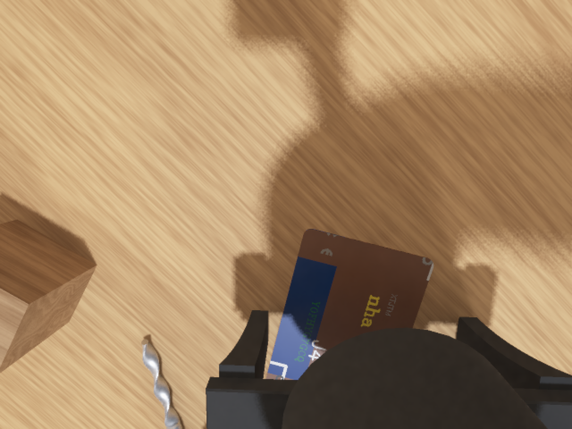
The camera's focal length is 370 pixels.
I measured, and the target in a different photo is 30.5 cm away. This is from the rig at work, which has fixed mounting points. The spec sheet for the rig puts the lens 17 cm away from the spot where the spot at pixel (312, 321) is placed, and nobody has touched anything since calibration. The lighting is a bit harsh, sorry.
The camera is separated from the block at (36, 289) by 14 cm.
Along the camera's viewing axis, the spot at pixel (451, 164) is 15.3 cm out.
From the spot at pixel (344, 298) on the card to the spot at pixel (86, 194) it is 12.5 cm.
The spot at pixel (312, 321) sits 17 cm from the camera.
